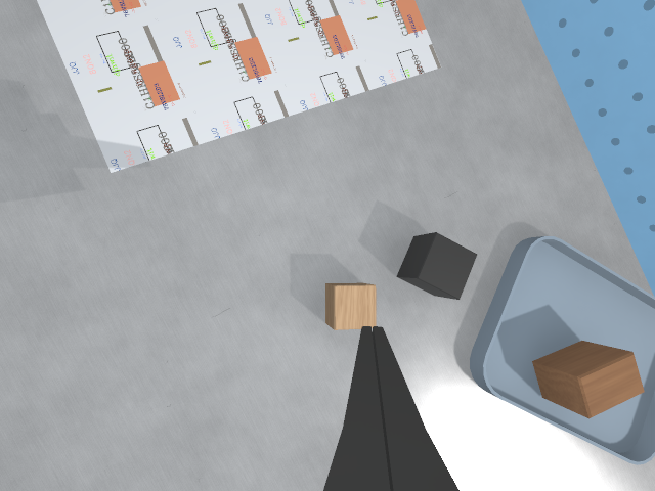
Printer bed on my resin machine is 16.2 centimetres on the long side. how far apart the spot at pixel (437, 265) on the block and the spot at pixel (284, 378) 15 centimetres
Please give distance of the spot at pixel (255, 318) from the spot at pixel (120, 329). 9.7 centimetres
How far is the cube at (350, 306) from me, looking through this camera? 25.4 centimetres
